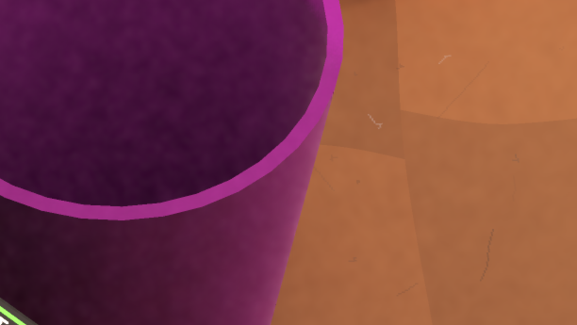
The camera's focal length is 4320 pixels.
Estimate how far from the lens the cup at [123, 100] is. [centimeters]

86.9 cm.

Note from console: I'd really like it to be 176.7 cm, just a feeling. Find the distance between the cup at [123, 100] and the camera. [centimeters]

86.9 cm.

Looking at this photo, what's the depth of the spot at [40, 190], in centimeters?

88.1 cm.

